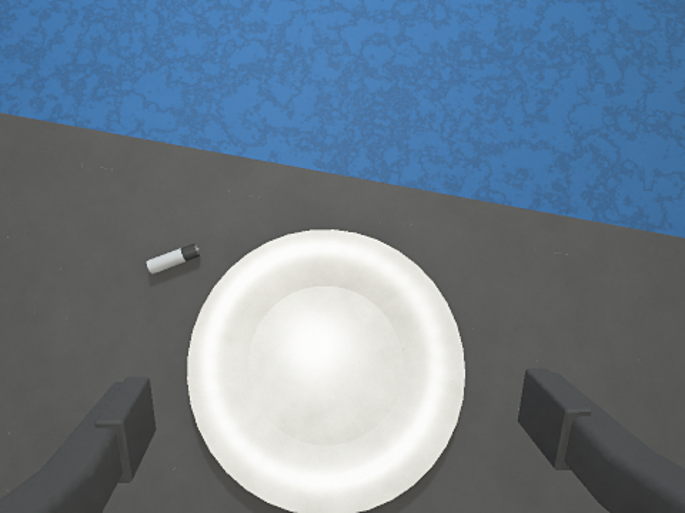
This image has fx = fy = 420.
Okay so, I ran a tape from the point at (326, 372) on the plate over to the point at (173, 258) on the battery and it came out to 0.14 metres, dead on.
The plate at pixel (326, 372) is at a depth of 0.3 metres.
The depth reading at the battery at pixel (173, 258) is 0.3 metres.
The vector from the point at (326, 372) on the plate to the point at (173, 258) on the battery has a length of 0.14 metres.
